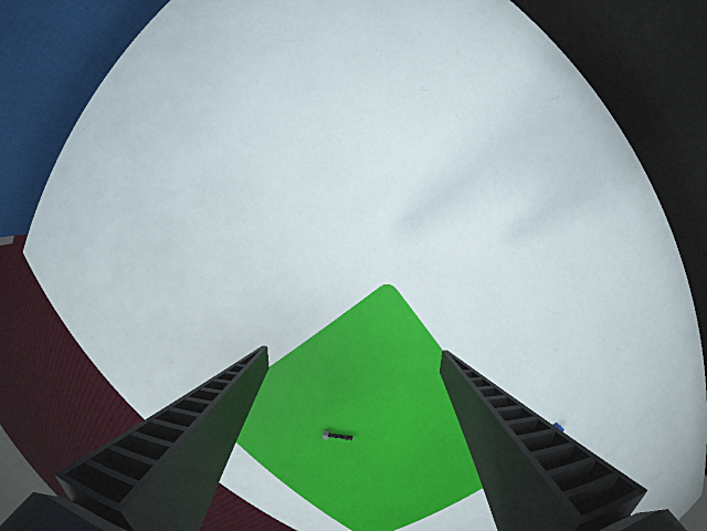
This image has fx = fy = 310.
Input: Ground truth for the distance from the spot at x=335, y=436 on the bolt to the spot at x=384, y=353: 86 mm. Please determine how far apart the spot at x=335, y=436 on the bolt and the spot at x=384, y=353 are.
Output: 86 mm
